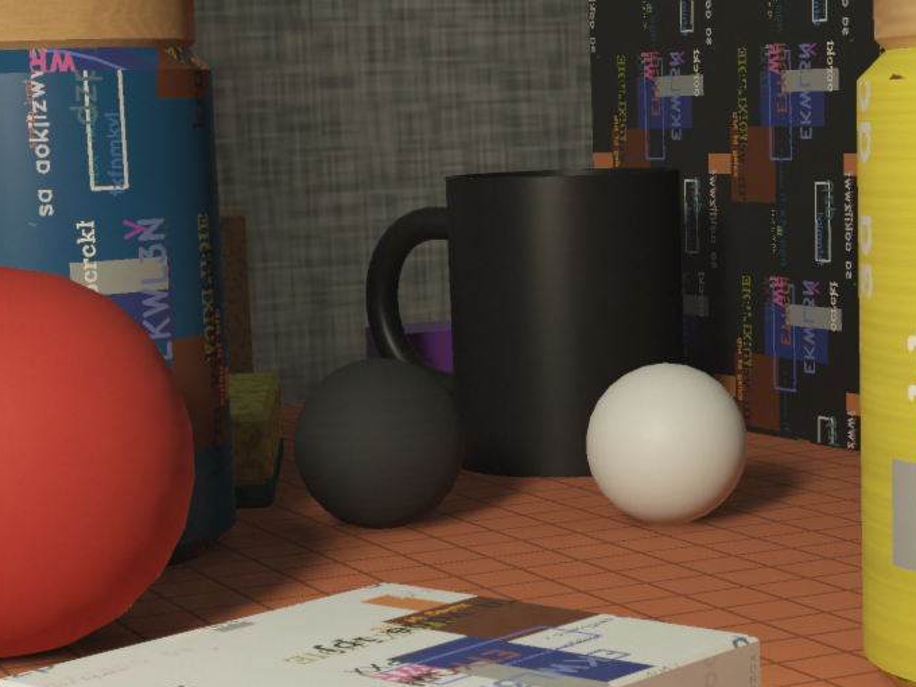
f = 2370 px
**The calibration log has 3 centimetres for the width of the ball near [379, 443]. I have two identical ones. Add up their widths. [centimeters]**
Going by the figure you gave, it's 6 centimetres.

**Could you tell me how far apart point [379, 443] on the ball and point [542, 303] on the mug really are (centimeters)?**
7.5 centimetres

